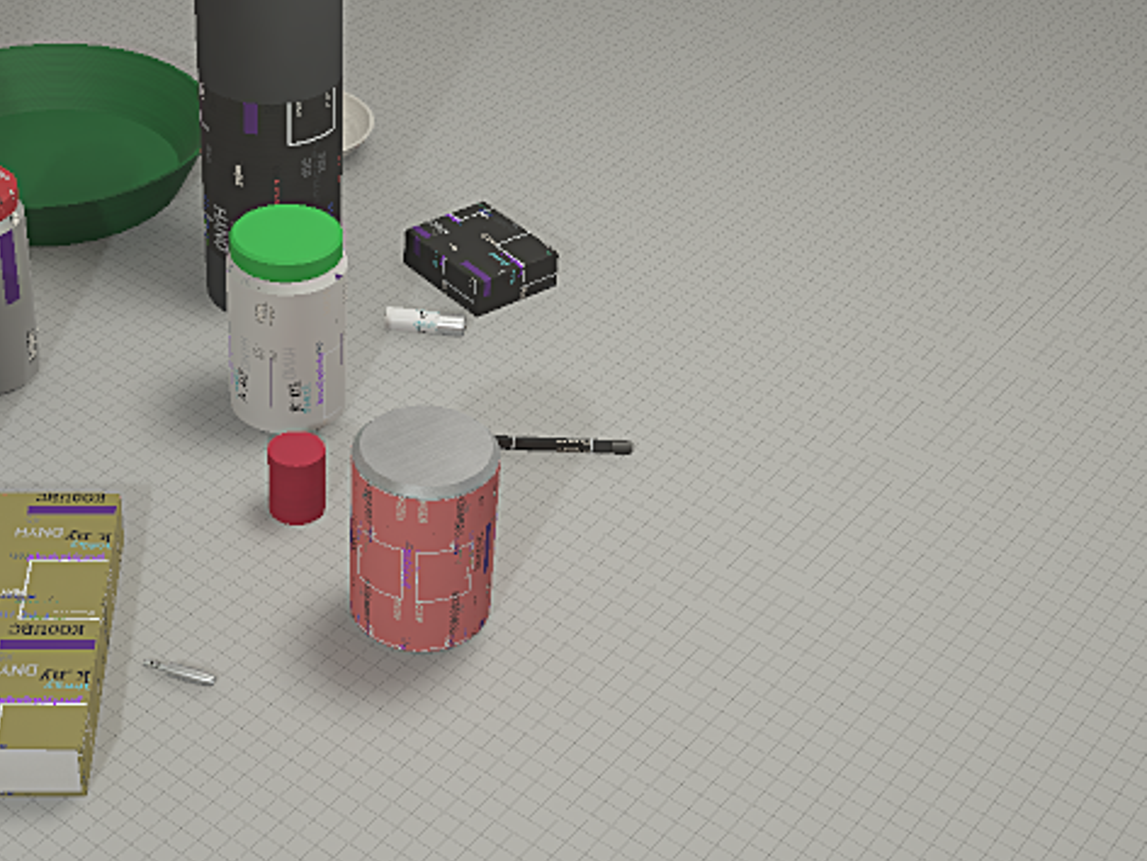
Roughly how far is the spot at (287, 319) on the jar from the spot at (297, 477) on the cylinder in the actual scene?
~0.093 meters
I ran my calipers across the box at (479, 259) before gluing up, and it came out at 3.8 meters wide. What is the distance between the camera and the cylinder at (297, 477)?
~1.052 meters
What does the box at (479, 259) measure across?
Roughly 0.086 meters. The 3.8 meters figure must have the wrong number or unit.
